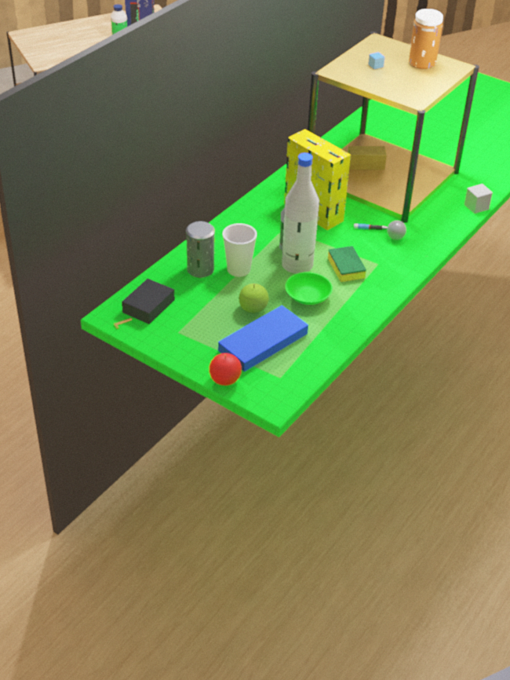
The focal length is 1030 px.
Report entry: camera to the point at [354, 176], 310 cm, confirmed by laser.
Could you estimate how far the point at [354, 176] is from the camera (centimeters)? 310 cm.
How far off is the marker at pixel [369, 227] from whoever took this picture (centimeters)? Around 292 cm.
